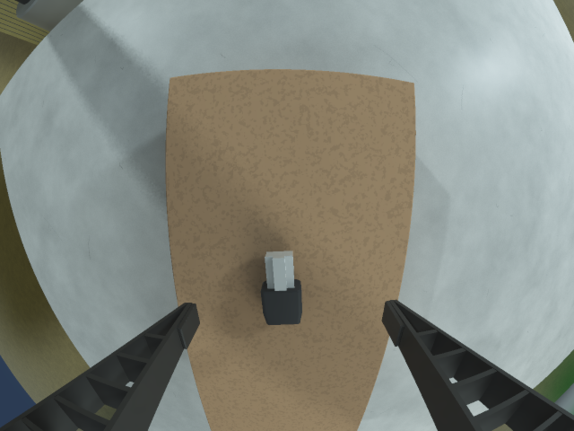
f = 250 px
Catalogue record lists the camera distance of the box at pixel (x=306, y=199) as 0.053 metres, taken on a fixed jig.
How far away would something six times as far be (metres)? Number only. 0.318
